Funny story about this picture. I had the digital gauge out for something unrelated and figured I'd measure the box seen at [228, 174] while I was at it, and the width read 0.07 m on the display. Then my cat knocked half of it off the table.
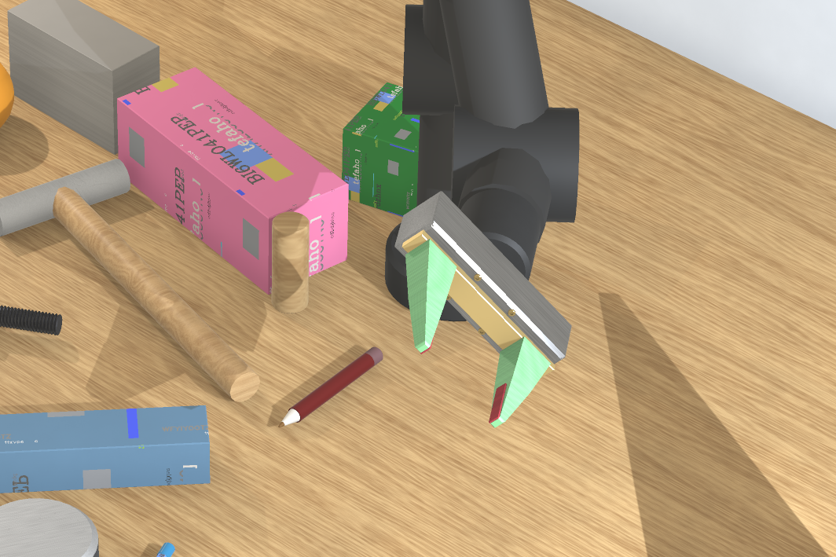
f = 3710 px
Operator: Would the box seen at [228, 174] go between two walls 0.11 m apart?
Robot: yep
